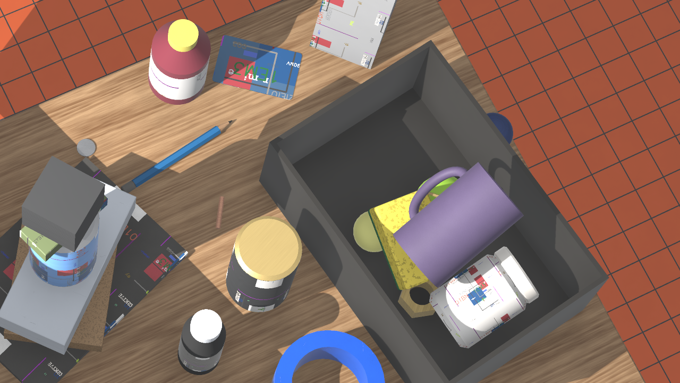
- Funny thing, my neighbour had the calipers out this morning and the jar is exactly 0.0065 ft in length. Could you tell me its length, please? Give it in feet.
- Roughly 0.3 ft. The 0.0065 ft figure must have the wrong number or unit.
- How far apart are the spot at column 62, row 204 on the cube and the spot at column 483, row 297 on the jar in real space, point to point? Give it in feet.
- 1.5 ft
